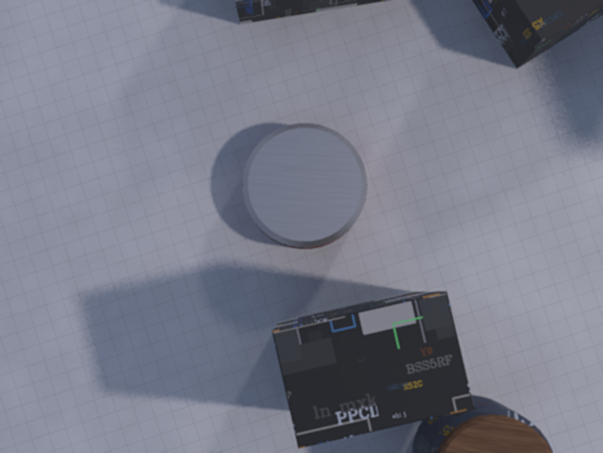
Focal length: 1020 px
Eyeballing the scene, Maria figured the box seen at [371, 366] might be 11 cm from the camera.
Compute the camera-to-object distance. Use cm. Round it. about 55 cm
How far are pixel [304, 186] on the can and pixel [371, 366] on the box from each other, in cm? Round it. about 18 cm
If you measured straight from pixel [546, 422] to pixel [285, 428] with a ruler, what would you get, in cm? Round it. about 18 cm
